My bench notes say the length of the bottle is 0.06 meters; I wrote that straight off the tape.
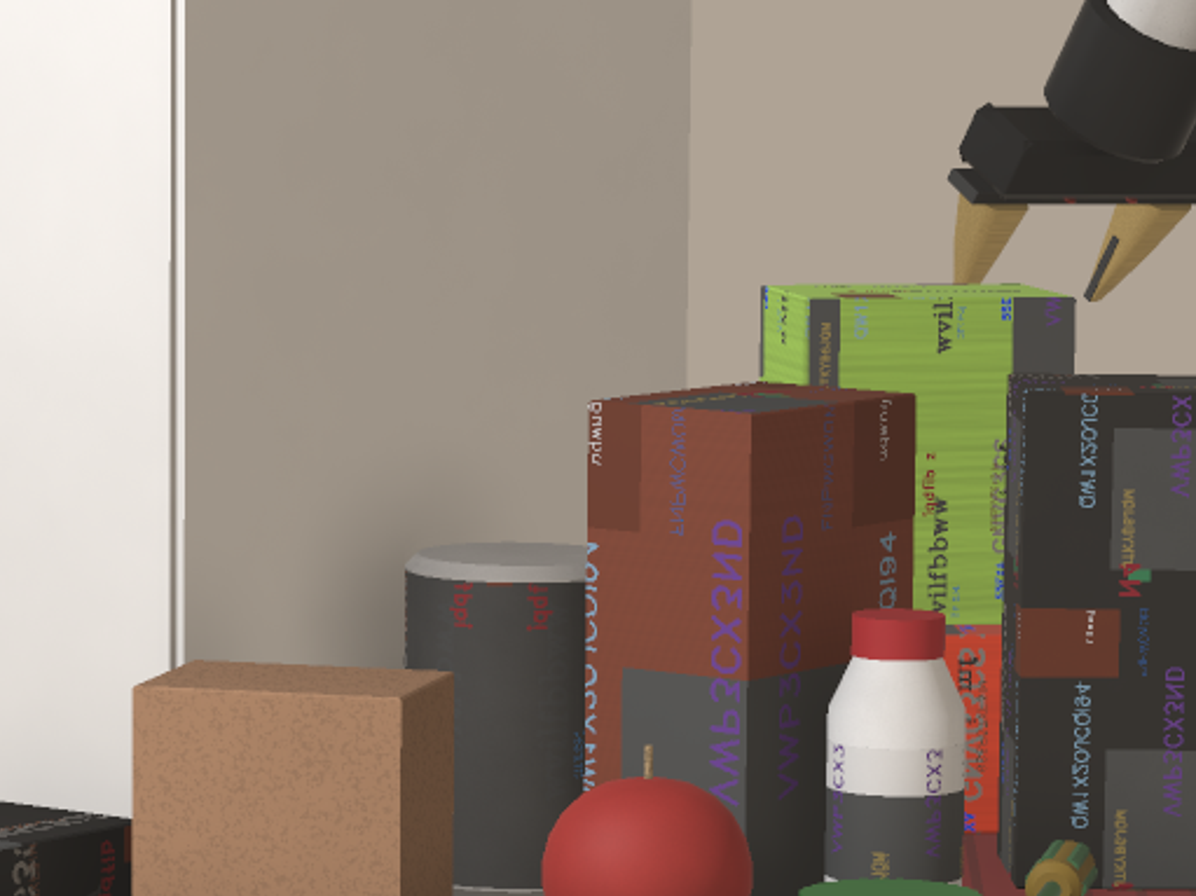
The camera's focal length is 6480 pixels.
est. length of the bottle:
0.06 meters
